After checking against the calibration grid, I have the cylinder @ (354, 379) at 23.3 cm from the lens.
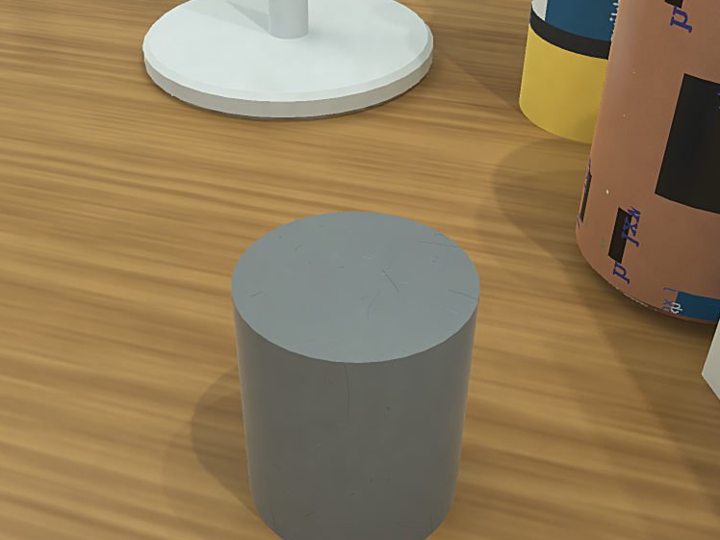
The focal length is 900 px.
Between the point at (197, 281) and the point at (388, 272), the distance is 15.4 cm.
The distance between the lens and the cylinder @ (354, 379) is 23.3 cm.
